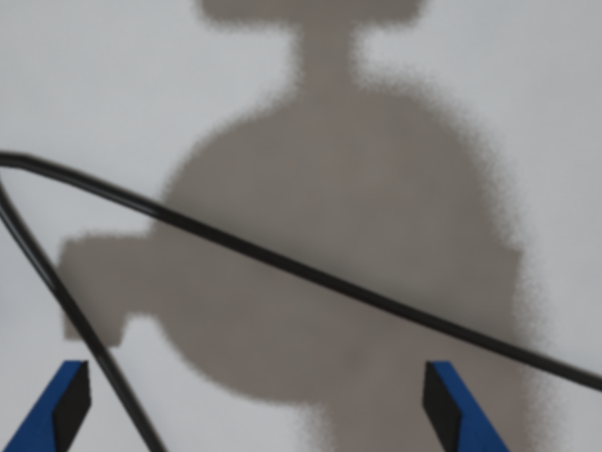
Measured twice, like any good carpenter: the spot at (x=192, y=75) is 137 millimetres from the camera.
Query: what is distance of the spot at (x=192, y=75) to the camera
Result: Depth: 137 millimetres.
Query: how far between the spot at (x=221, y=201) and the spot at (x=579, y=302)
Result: It comes to 107 millimetres.
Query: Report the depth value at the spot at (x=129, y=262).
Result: Depth: 153 millimetres.
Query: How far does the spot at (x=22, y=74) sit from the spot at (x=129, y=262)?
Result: I get 58 millimetres.
